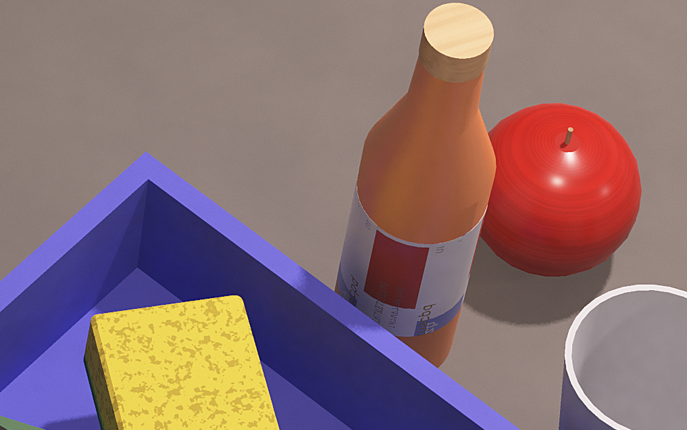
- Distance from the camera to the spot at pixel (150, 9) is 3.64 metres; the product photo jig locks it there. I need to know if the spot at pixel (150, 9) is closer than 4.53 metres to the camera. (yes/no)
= Yes.
